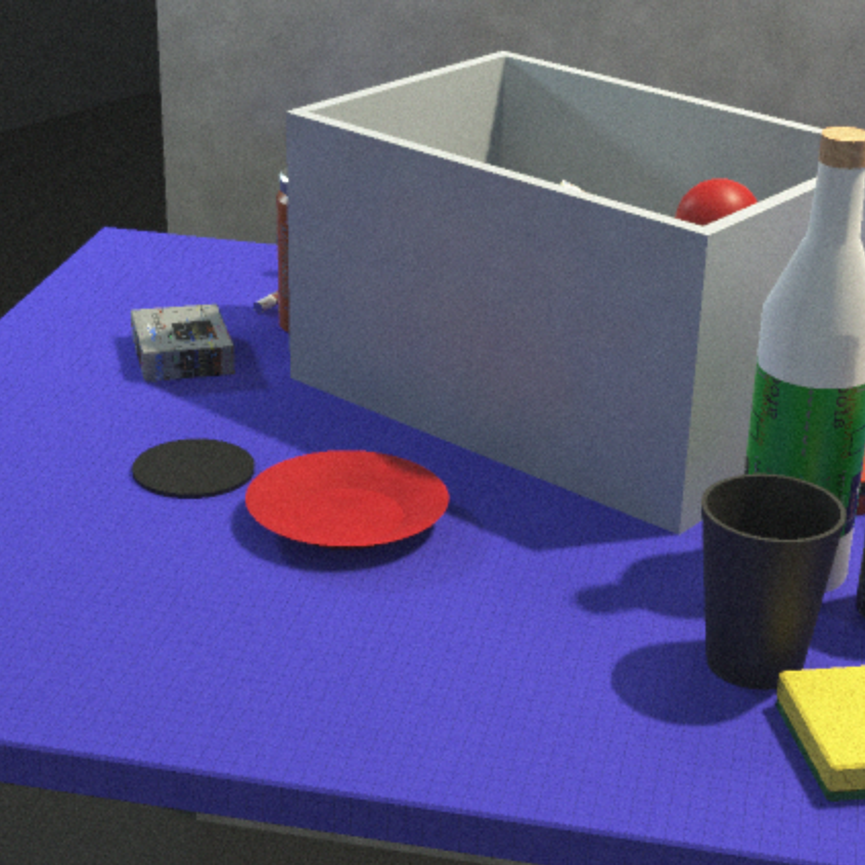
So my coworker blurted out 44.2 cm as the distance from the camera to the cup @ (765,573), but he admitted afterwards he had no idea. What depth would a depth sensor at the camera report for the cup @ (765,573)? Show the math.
True size ≈ 7.2 cm
Endpoints: (704, 581), (827, 581)
Size in the image = 827 − 704 = 123 px
Focal length ≈ 1840 px
Depth = focal length × true size ÷ size in the image = 1840 × 7.2 ÷ 123 = 107.7 cm
